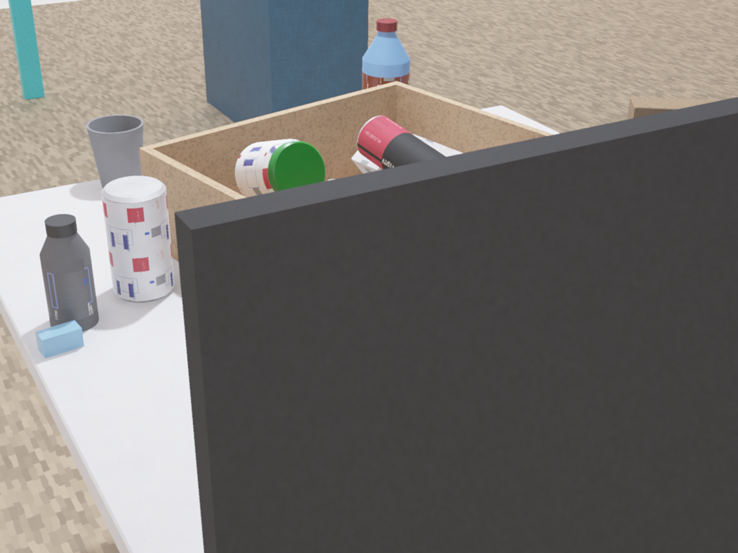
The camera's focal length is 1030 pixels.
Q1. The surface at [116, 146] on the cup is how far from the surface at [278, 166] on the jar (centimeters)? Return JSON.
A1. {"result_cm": 30}

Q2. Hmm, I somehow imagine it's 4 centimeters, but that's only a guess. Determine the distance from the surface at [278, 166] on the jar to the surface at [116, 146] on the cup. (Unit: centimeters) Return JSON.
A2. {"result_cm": 30}

